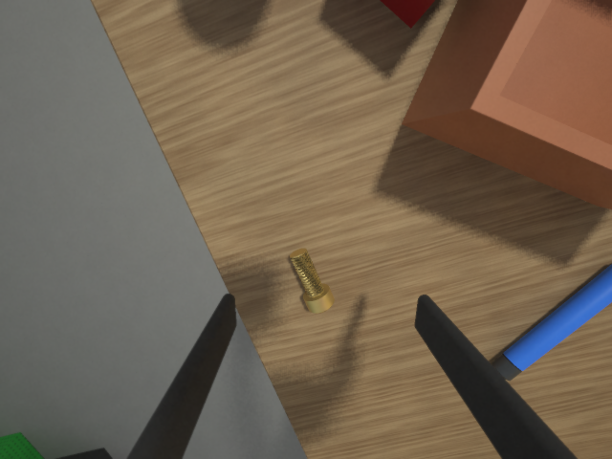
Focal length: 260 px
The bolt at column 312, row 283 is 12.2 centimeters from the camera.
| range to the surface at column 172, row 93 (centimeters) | 10.8 |
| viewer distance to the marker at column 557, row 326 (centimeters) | 12.8 |
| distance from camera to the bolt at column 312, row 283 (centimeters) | 12.2 |
